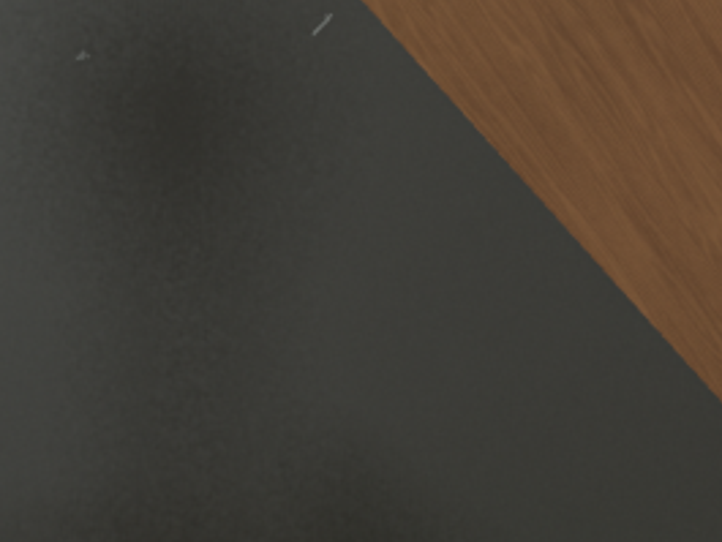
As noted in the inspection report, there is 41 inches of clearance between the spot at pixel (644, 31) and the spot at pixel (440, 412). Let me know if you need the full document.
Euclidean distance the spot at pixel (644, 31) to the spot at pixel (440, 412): 41 inches
